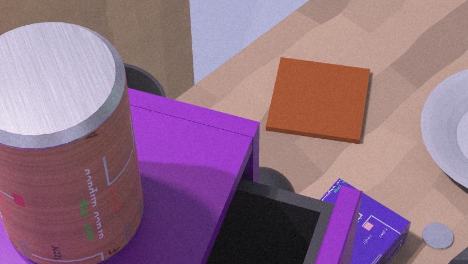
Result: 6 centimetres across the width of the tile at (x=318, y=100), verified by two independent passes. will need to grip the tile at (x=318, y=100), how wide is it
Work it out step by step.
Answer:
Actual size = 6.0 cm (given)
There's nothing to calculate: the width is 6.0 cm.
